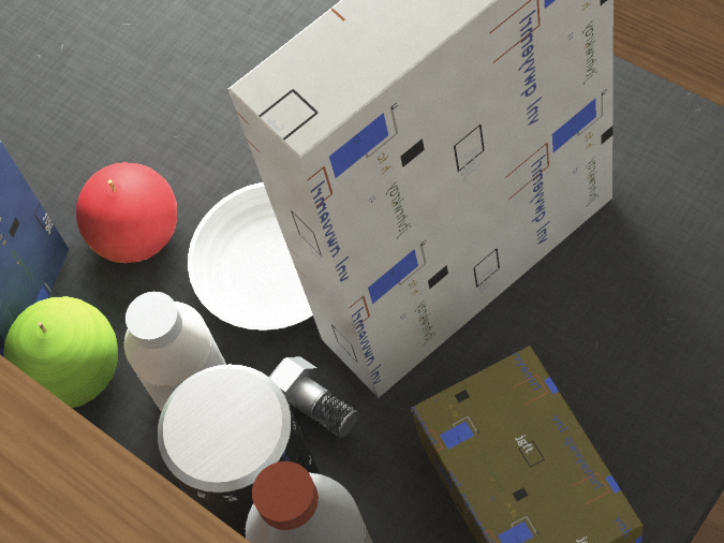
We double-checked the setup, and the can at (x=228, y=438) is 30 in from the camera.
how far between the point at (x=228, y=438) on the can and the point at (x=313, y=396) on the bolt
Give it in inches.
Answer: 3.8 in
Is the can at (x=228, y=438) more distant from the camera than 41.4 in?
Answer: No
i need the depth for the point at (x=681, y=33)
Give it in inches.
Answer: 62.9 in
